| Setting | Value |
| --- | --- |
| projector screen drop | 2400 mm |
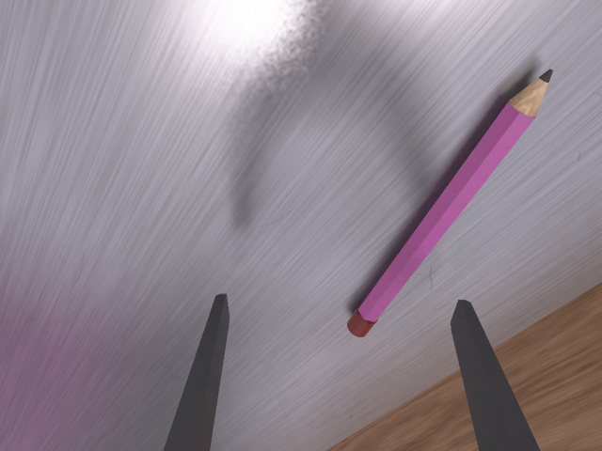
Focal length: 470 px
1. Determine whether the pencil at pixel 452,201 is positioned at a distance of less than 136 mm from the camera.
yes
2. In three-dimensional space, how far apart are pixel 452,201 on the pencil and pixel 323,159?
I get 33 mm.
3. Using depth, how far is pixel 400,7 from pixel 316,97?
It comes to 24 mm.
